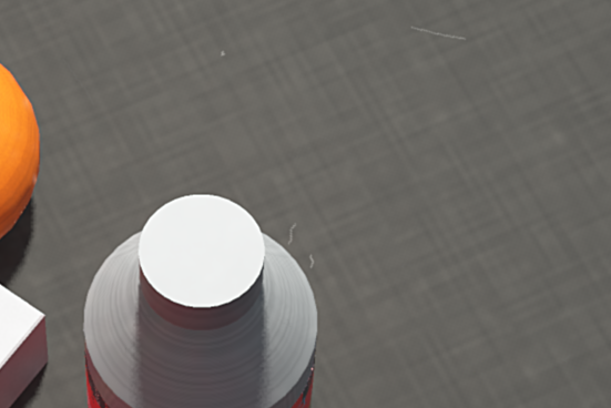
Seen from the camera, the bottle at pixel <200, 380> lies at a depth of 79 cm.
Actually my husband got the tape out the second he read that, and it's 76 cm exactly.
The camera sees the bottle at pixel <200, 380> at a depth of 76 cm.
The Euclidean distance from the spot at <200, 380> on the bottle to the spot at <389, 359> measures 12 cm.
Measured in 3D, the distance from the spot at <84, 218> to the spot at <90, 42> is 6 cm.
